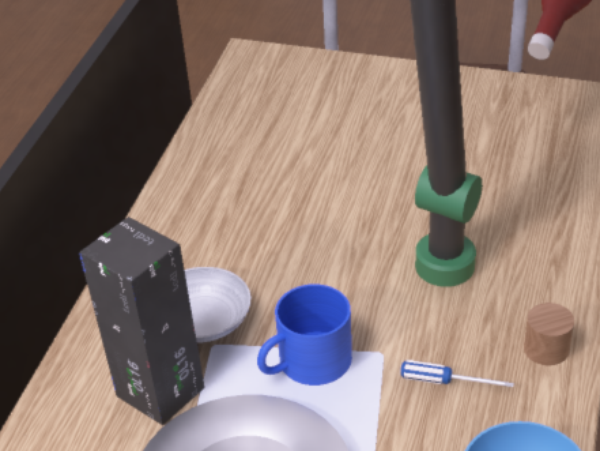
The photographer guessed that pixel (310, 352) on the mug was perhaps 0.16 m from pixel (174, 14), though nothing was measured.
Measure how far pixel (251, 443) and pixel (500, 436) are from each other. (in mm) Estimated: 274 mm.
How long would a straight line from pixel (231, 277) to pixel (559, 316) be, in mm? The distance is about 405 mm.
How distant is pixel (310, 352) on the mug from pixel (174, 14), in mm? I'd say 813 mm.
